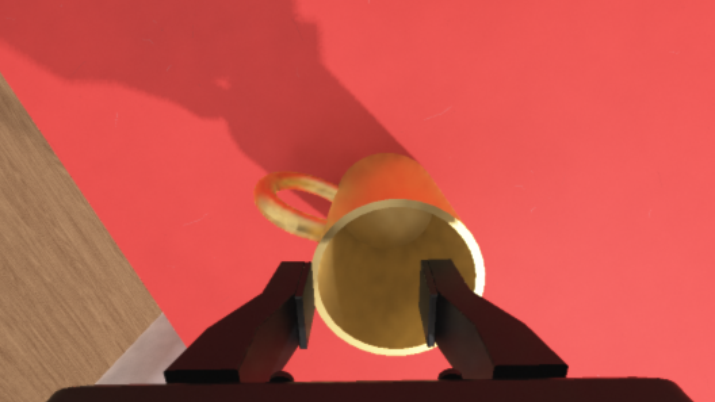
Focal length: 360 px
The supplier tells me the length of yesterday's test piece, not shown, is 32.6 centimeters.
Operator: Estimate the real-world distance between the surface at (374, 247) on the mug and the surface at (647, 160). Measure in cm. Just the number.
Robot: 17.9
